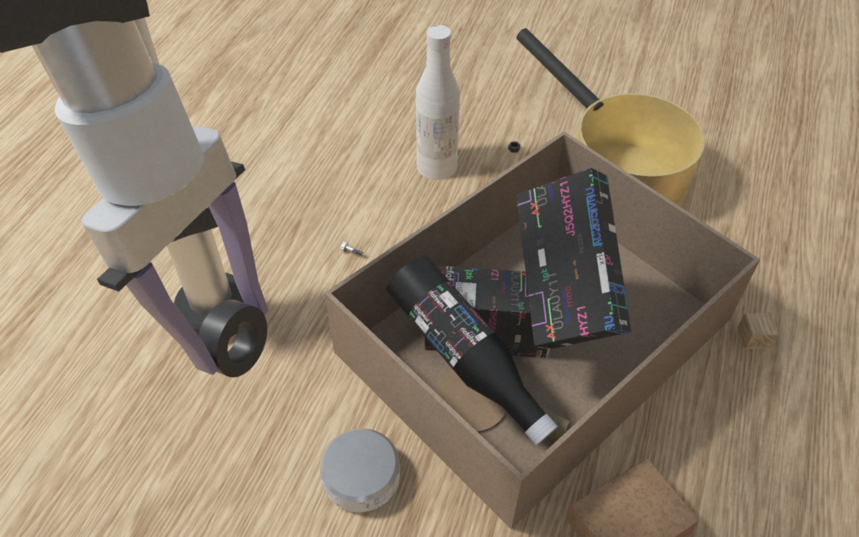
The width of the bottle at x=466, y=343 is 0.058 metres.
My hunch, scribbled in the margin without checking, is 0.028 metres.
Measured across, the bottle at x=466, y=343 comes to 0.058 metres.
